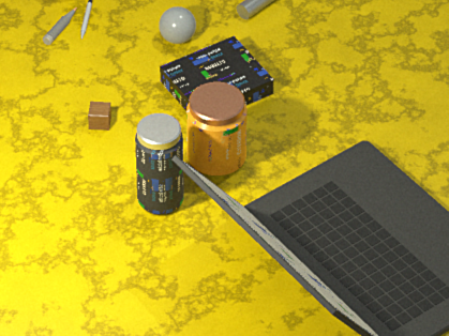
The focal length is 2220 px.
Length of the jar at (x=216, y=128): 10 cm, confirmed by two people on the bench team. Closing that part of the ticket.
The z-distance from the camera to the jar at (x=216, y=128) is 235 cm.
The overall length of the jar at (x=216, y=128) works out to 10 cm.
